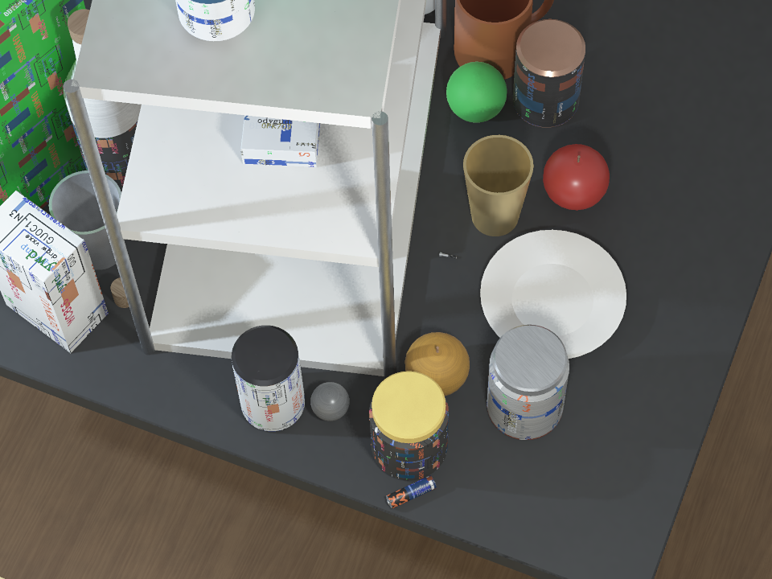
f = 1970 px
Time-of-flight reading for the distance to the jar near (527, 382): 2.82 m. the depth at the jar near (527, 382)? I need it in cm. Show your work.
Depth = 282.0 cm (your figure)
Answer: 282.0 cm
